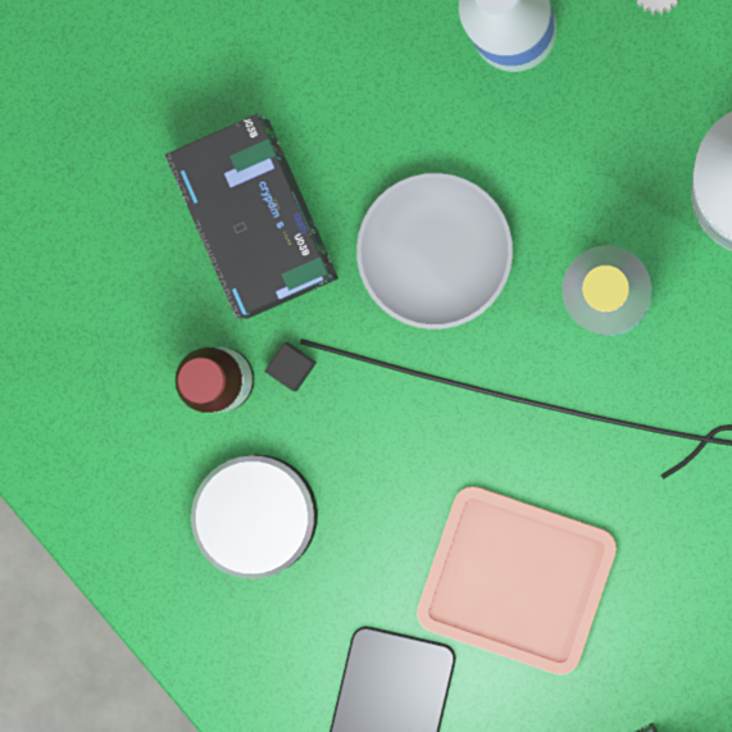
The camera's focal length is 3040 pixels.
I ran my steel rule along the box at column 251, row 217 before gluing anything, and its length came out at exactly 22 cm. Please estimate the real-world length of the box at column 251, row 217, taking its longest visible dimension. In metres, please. 0.22 m.
